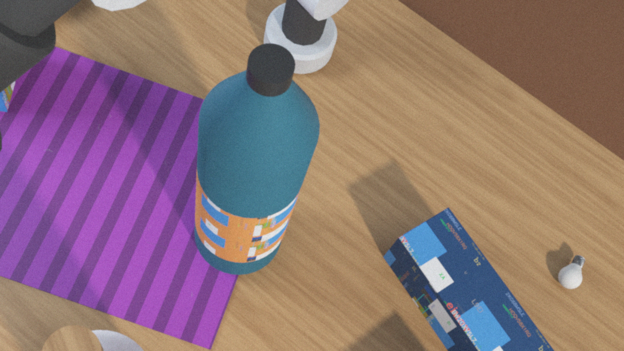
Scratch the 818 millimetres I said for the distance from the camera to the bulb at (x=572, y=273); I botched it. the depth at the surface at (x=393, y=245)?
Roughly 713 millimetres from the viewpoint.
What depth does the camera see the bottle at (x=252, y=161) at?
Maybe 497 millimetres.
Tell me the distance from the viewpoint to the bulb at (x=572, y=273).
Around 750 millimetres.
